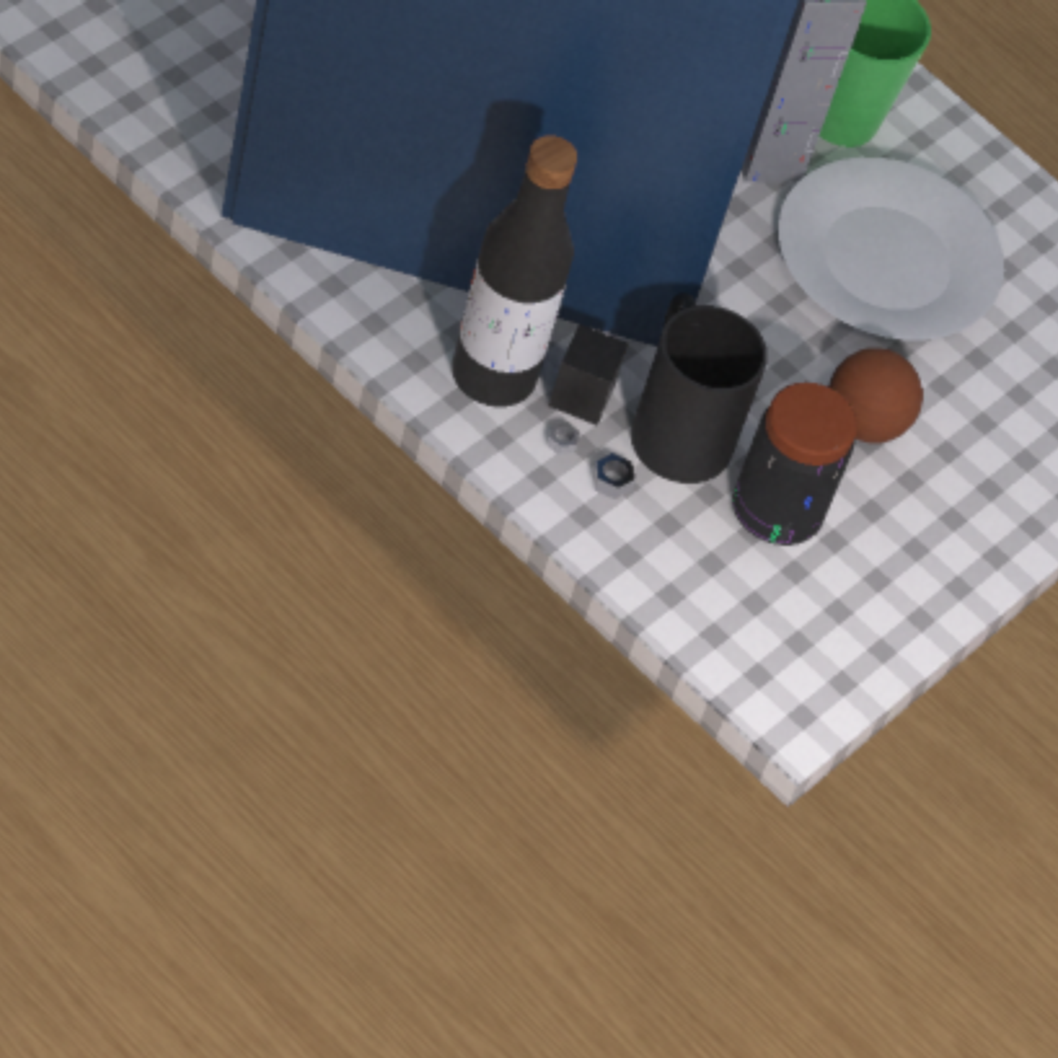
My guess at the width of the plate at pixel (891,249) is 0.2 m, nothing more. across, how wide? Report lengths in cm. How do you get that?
Depth ~ 262.3 cm
Endpoints: (782, 248), (999, 248)
Size in the image = 999 - 782 = 217 px
Focal length ~ 3620 px
True size = depth * size in the image / focal length = 262.3 * 217 / 3620 = 15.7 cm
